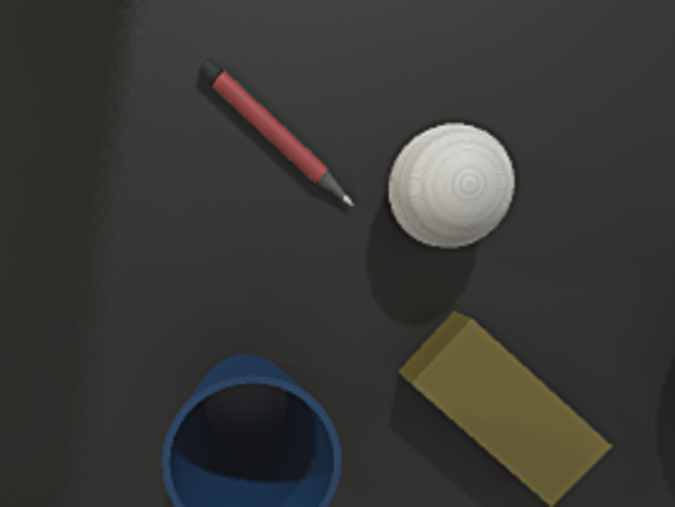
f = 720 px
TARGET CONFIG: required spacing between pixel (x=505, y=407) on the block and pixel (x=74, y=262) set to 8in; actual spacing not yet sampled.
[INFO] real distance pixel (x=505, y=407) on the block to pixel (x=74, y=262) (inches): 9
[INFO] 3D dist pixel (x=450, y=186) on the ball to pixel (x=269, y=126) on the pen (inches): 4
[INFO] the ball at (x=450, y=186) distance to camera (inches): 13
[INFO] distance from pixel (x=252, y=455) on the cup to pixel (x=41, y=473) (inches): 5
